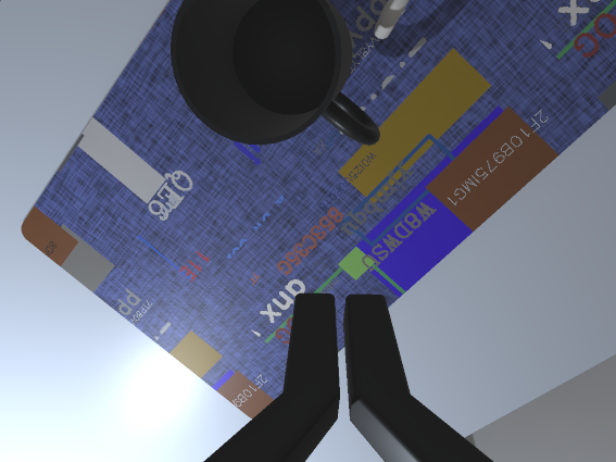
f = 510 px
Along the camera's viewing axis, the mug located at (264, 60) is 0.363 m out.
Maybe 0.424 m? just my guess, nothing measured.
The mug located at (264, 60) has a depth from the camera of 0.363 m.
